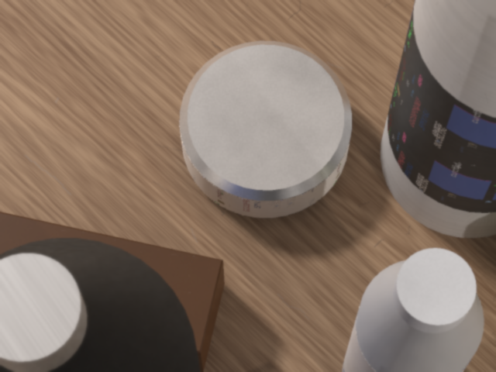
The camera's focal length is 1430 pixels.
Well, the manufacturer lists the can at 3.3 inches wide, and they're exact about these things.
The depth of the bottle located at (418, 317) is 21.1 inches.
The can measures 3.3 inches across.
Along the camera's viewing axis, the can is 27.5 inches out.
